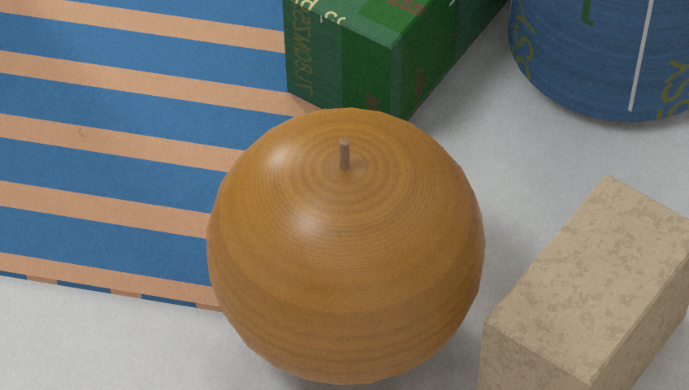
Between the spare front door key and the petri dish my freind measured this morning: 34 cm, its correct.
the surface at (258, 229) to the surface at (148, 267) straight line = 7.9 cm
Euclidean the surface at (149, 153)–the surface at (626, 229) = 15.6 cm
